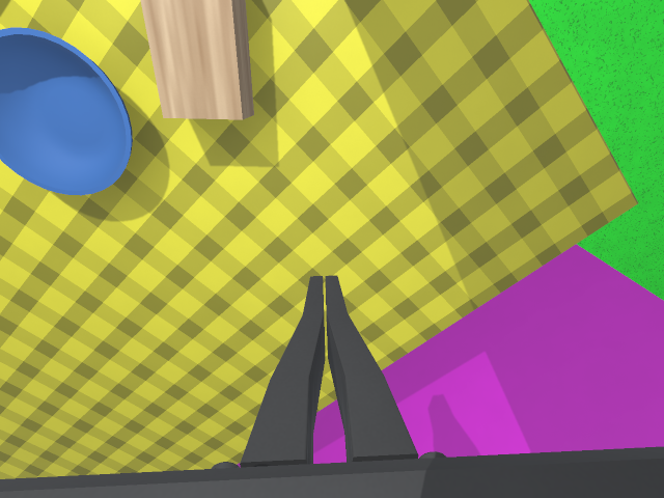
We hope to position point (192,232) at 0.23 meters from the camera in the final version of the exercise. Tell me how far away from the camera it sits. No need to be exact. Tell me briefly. It's roughly 0.25 meters from the lens.
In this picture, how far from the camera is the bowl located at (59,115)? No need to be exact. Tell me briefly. About 0.21 meters.
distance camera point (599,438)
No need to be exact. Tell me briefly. Estimated at 0.33 meters.
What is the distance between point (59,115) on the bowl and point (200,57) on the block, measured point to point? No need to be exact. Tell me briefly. Around 0.11 meters.
